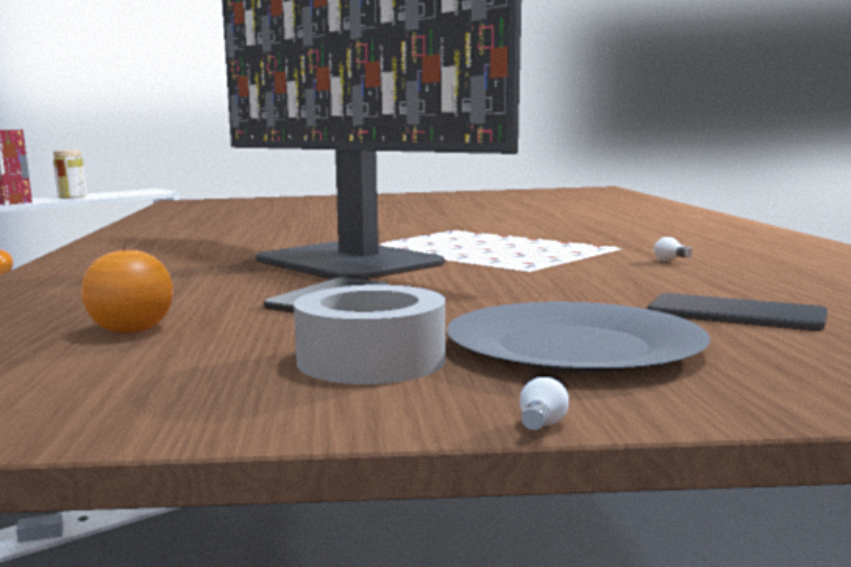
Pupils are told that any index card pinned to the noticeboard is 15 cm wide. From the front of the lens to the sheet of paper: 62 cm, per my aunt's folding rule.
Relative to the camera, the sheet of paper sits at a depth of 62 cm.
